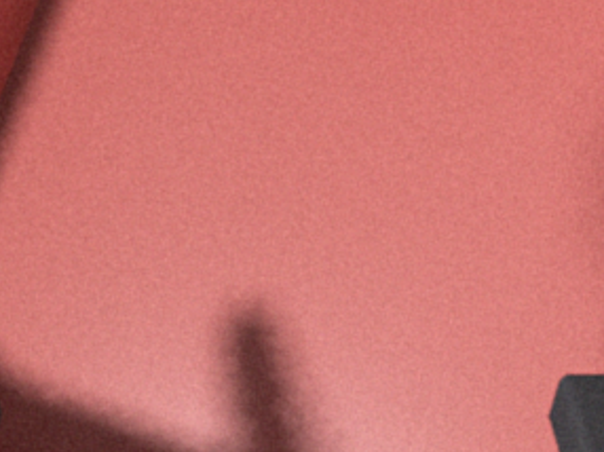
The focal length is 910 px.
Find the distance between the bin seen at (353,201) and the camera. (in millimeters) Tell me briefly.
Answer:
168mm or so.
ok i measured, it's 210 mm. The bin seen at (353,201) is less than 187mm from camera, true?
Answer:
No
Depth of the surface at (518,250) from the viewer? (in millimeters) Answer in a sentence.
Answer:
The camera is 201mm from the surface at (518,250).
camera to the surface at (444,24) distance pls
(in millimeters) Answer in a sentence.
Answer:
That's 216mm.
